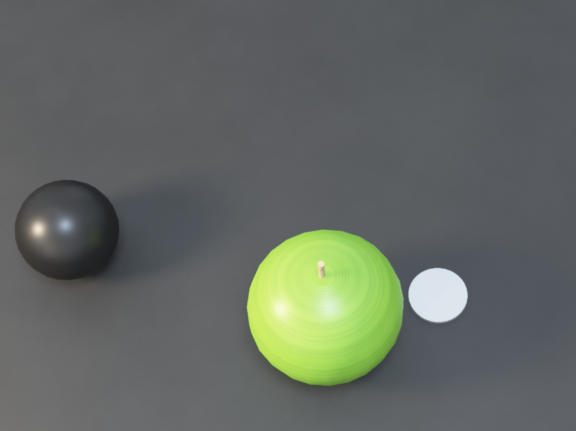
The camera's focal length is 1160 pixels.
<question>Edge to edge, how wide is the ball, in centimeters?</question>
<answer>4.2 centimeters.</answer>
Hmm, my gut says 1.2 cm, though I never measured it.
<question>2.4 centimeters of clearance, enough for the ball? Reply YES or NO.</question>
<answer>NO.</answer>
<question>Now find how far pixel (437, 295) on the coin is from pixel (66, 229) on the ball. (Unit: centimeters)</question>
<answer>15.8 centimeters.</answer>
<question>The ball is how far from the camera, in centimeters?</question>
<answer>47.4 centimeters.</answer>
